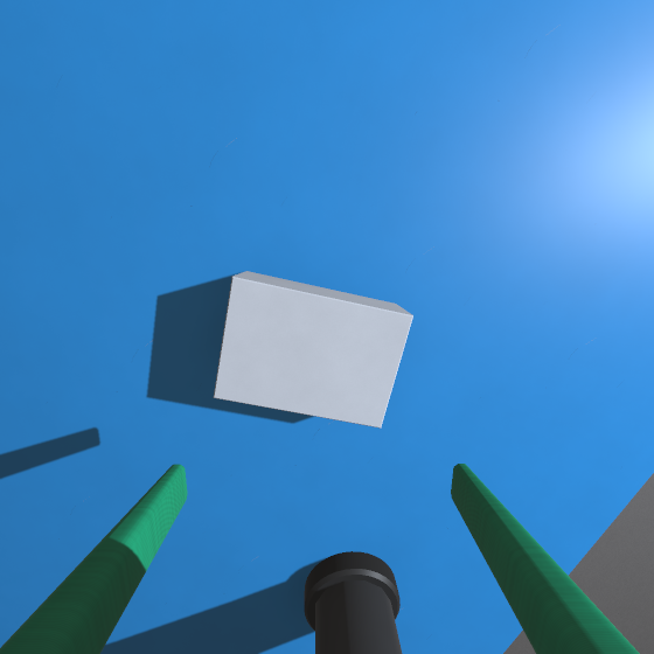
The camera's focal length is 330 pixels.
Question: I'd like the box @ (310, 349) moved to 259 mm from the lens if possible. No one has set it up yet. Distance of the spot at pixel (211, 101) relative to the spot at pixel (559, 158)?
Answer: 245 mm

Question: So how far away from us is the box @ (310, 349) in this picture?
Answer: 210 mm

